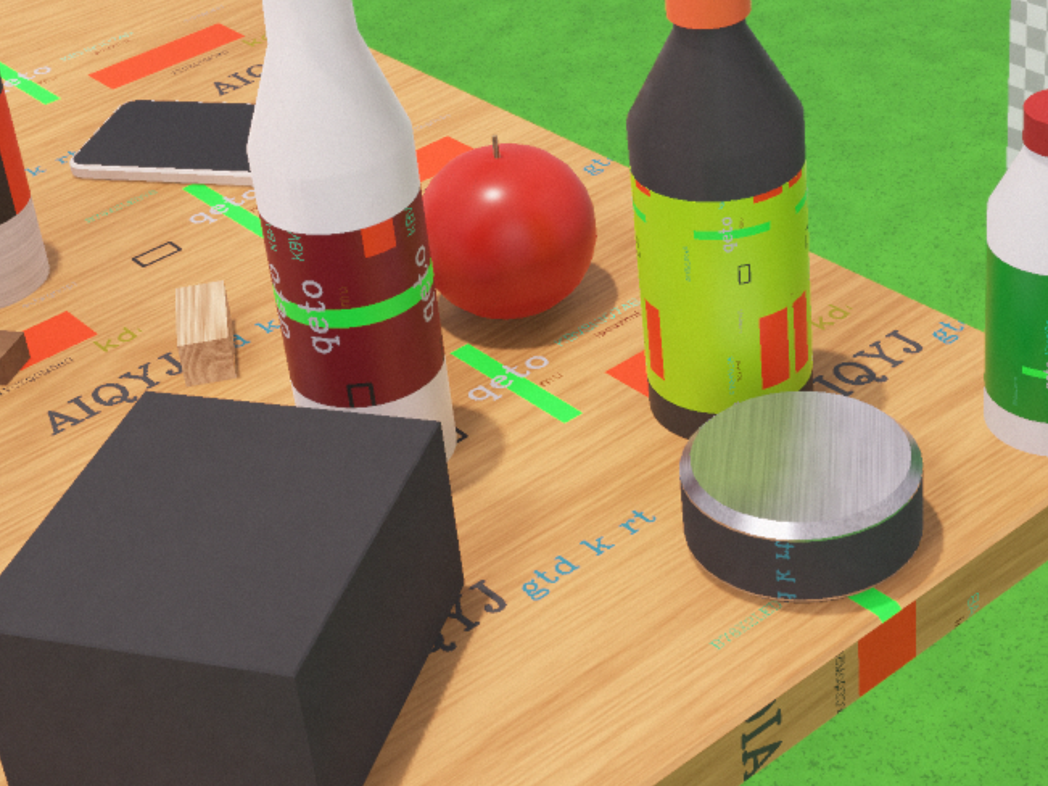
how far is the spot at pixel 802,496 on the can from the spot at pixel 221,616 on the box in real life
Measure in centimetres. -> My estimate is 20.5cm.
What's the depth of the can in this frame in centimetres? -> Approximately 69.8cm.
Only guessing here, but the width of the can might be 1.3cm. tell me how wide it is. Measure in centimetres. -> roughly 8.2cm
